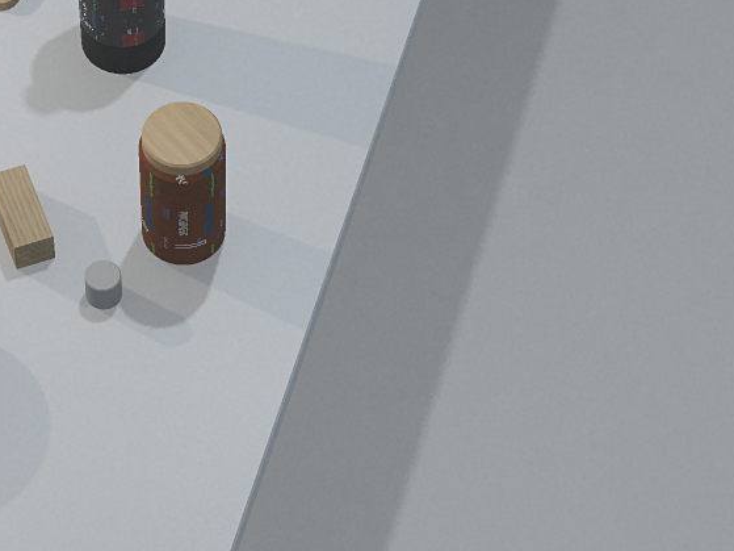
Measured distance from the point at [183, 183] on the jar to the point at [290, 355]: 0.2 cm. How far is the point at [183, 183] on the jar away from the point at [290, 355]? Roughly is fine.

Roughly 0.2 m. The 0.2 cm figure must have the wrong number or unit.

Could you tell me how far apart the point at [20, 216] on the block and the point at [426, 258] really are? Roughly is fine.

roughly 0.9 m

